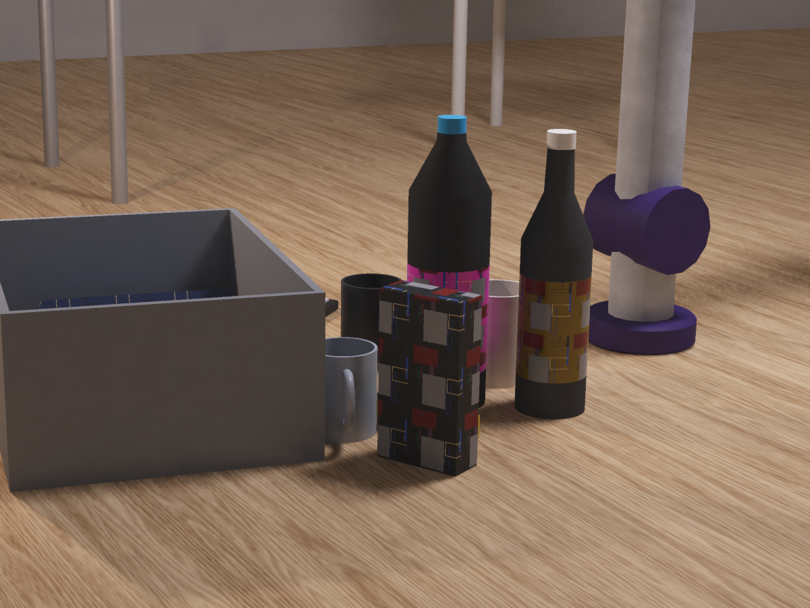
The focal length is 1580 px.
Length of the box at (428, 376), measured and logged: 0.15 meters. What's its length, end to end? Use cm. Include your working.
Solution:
Actual size ≈ 15.0 cm (from the question)
So the length is 15.0 cm.
